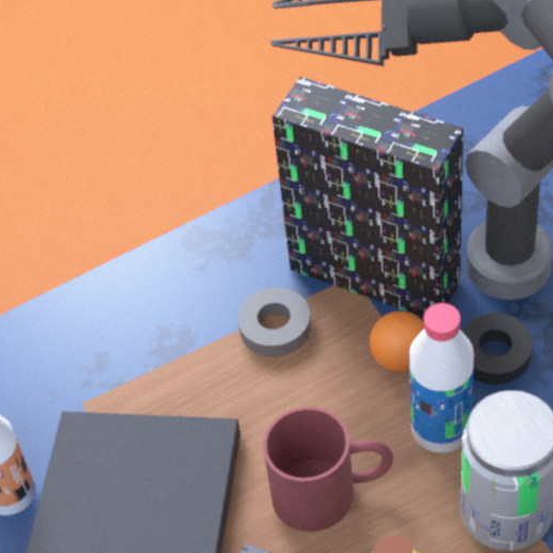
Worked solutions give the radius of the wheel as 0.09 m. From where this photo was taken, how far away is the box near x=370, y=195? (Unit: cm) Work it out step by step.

Physical size ≈ 17.7 cm
Opposite edges: (278, 169), (460, 227)
Size in the image = √((460 − 278)² + (227 − 169)²) = 191 px
Focal length ≈ 1480 px
Depth = focal length × physical size / size in the image = 1480 × 17.7 / 191 = 137.2 cm
